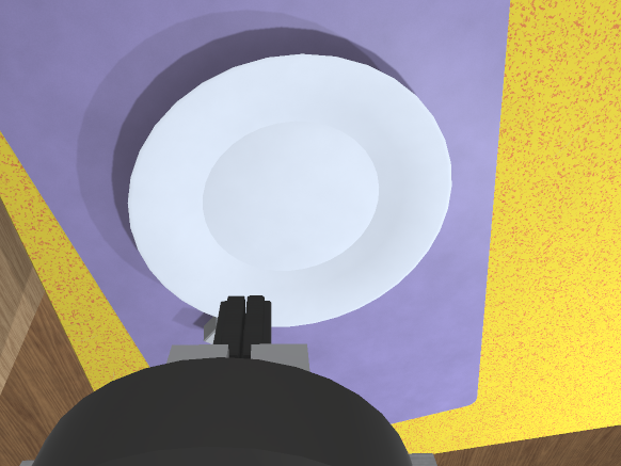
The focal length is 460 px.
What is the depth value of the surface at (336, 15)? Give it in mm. 304 millimeters
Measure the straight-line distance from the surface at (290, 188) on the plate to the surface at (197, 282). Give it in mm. 120 millimeters
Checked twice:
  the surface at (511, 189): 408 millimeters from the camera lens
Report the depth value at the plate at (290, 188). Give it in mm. 362 millimeters
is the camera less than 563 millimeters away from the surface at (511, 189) yes
